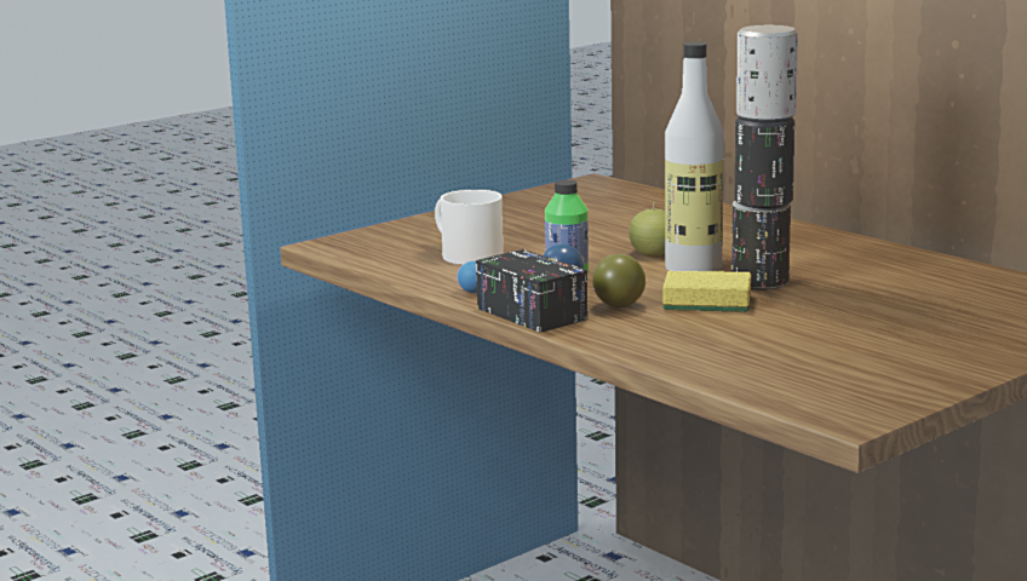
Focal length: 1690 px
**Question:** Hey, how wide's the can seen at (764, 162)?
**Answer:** 0.07 m

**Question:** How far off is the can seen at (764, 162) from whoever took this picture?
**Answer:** 2.1 m

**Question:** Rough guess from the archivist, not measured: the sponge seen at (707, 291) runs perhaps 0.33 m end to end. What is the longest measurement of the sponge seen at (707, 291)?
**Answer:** 0.11 m

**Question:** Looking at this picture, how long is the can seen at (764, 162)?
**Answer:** 0.11 m

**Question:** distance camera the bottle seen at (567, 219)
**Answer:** 2.21 m

